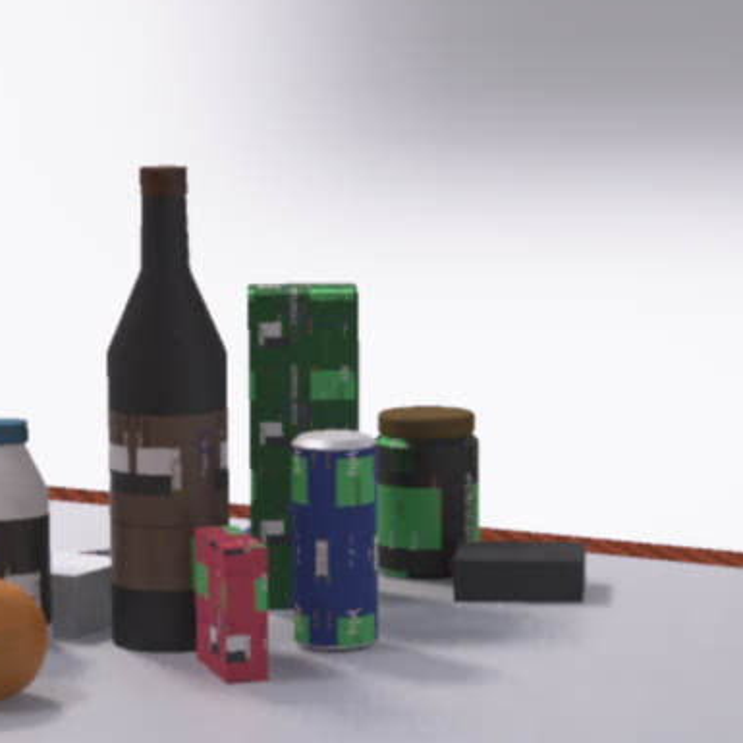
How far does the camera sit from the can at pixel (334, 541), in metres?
1.93 metres.
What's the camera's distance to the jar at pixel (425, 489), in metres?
2.15 metres.
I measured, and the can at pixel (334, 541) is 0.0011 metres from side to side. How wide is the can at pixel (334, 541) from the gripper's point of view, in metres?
About 0.05 metres, going by the photo. Is 0.0011 metres a typo?
